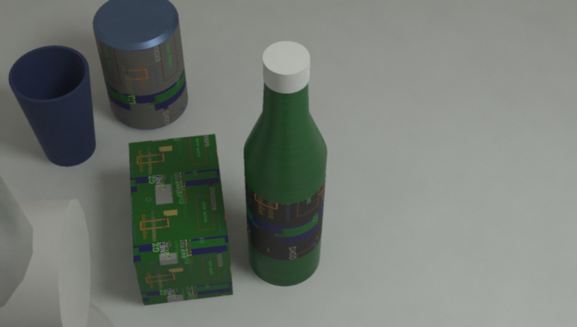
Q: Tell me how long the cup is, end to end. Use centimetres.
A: 10.8 cm
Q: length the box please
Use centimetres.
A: 13.3 cm
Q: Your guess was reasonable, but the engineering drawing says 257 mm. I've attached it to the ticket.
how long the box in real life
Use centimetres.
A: 25.7 cm
